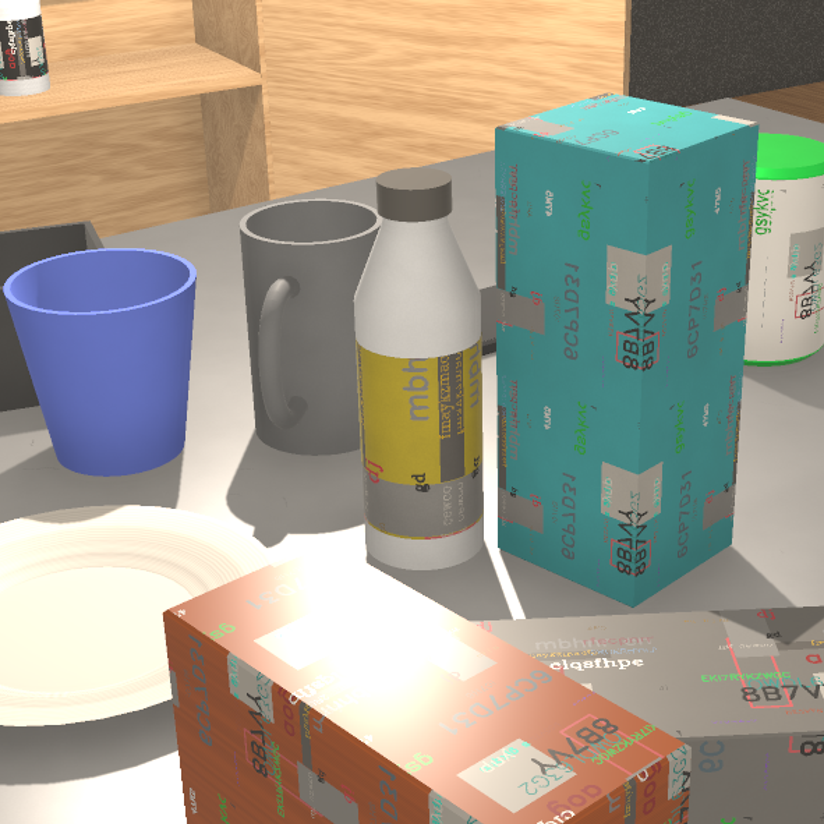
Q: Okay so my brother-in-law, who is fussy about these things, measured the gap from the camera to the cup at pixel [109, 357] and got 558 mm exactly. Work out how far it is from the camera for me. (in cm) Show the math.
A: Distance = 55.8 cm (given)
No estimate is needed, so the answer is 55.8 cm.
